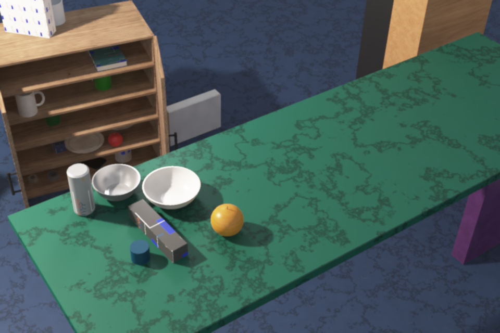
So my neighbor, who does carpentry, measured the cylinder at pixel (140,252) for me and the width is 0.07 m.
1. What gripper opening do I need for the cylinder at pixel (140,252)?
0.07 m
